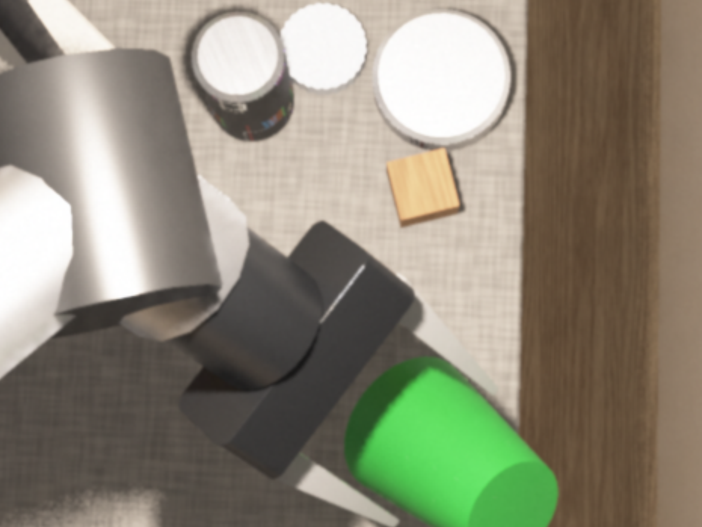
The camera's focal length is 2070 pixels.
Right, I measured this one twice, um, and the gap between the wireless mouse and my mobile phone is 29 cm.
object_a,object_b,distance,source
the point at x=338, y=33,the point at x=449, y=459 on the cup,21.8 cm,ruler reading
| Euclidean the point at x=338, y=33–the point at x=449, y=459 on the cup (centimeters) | 21.8 |
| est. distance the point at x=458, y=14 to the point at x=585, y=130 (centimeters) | 69.5 |
